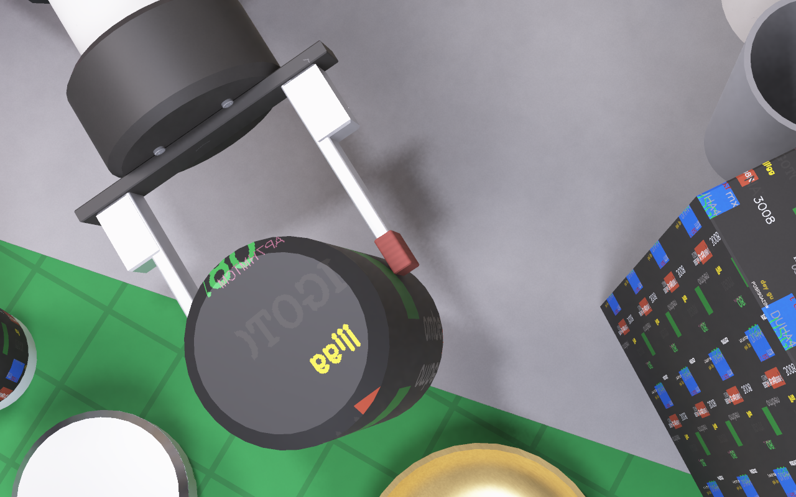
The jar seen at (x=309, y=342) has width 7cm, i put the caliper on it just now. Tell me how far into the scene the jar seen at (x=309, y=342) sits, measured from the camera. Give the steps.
True size ≈ 7.0 cm, as given
Endpoints: (275, 236), (346, 435)
Size in pixels = √((346 - 275)² + (435 - 236)²) = 211 px
Focal length ≈ 1200 px
Depth = focal length × true size / size in pixels = 1200 × 7.0 / 211 = 39.8 cm
